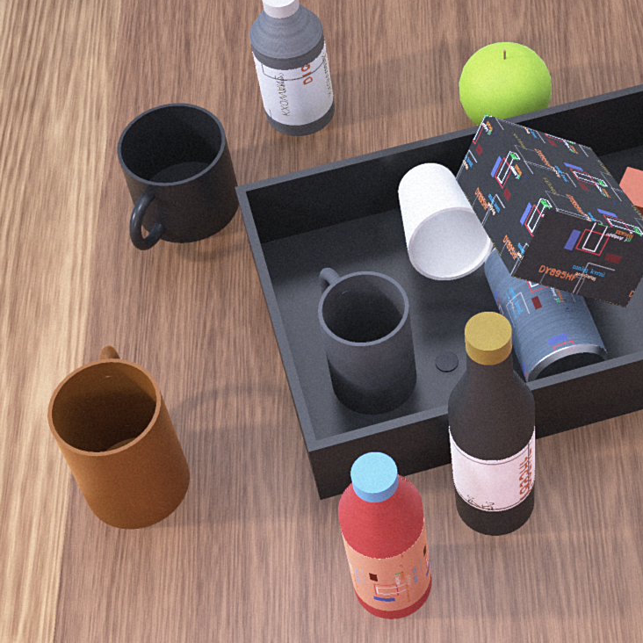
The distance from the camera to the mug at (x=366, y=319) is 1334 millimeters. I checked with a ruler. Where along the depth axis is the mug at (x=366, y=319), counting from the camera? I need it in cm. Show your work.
Distance from the camera: about 133.4 cm (from the question)
No estimate is needed, so the answer is 133.4 cm.
